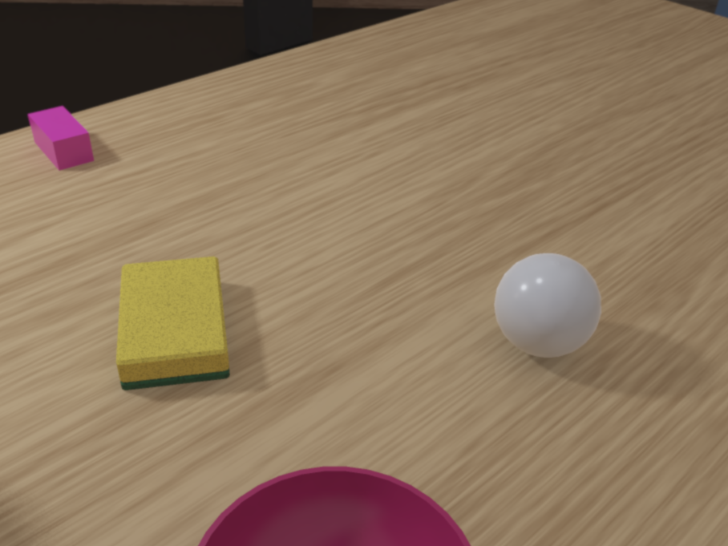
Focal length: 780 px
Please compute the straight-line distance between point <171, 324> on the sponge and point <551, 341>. 235 mm.
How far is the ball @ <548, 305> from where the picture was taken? 468 mm.
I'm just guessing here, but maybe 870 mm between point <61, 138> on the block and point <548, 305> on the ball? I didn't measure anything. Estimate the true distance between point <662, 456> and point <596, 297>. 100 mm.
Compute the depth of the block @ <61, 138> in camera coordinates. 666 mm.
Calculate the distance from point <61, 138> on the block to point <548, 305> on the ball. 441 mm.
